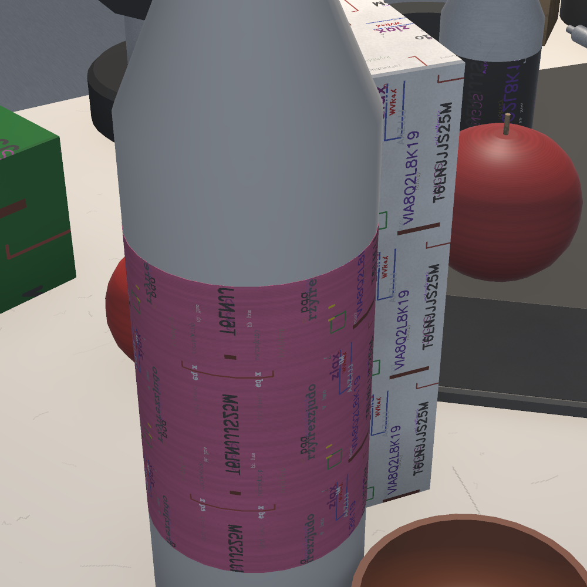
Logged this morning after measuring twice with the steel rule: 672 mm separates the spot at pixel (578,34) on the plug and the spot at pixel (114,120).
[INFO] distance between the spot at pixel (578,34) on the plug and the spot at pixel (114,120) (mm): 672
